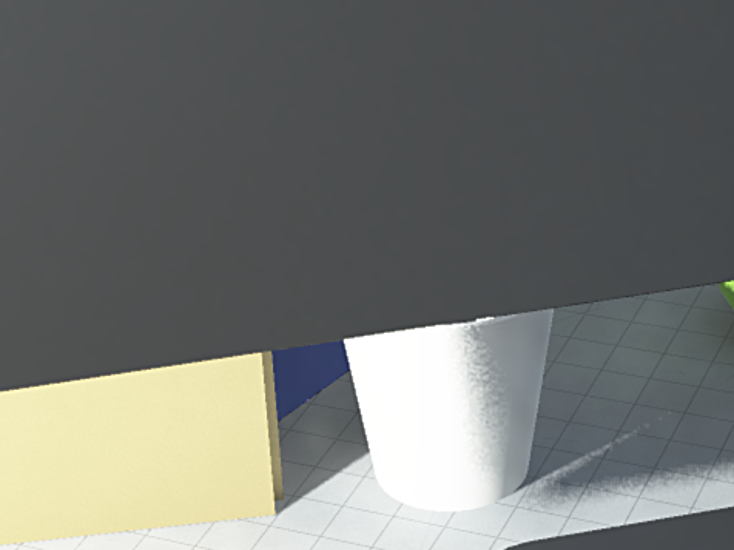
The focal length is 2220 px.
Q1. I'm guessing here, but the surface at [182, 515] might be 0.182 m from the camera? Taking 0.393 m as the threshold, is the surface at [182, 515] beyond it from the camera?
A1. yes

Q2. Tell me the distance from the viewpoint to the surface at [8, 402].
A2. The surface at [8, 402] has a depth from the camera of 0.693 m.

